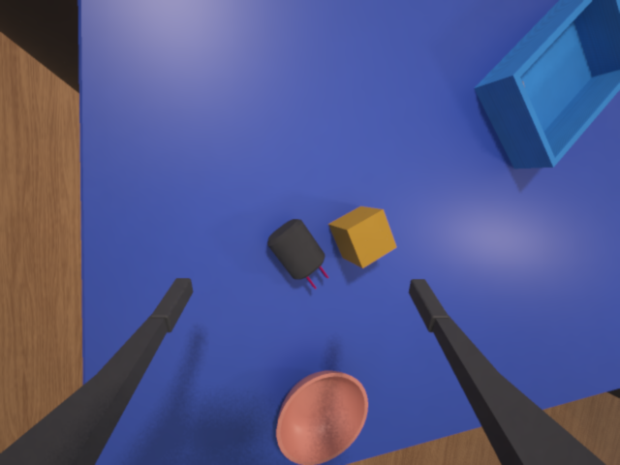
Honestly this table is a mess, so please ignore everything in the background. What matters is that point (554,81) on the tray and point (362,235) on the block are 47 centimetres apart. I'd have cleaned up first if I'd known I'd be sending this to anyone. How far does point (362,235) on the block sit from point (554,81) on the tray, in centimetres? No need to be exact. 47
